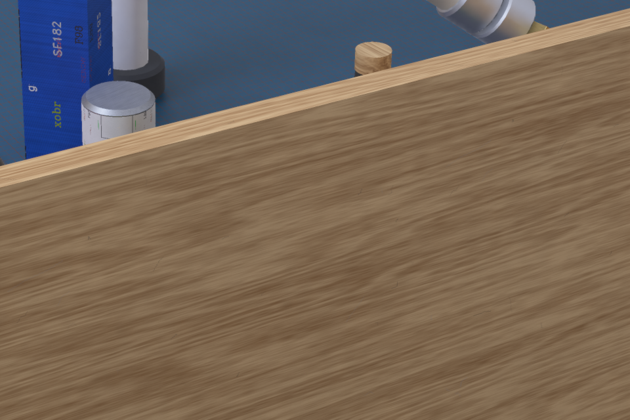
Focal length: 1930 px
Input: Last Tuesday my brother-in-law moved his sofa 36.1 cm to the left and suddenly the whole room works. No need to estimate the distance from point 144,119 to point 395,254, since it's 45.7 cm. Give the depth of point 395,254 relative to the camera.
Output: Depth: 81.7 cm.
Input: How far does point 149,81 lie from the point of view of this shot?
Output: That's 142.7 cm.
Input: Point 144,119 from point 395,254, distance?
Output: I get 45.7 cm.
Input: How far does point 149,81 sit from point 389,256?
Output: I get 64.1 cm.
